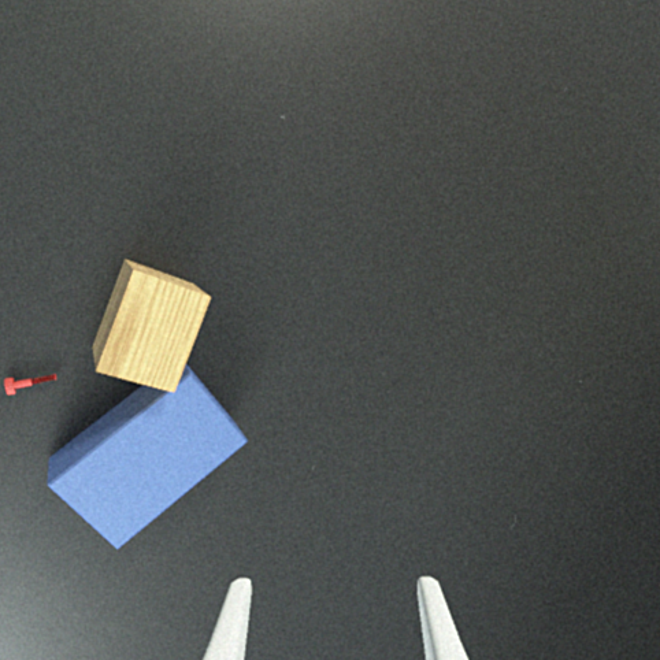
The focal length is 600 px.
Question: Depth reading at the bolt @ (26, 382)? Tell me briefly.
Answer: Roughly 0.358 meters from the viewpoint.

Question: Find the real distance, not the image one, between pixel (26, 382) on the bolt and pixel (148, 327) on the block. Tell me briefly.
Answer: Around 0.092 meters, point to point.

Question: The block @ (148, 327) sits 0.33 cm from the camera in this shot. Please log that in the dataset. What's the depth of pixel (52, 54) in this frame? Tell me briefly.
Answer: Roughly 0.335 meters.

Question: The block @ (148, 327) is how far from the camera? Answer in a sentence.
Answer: Roughly 0.33 meters. The 0.33 cm figure must have the wrong number or unit.

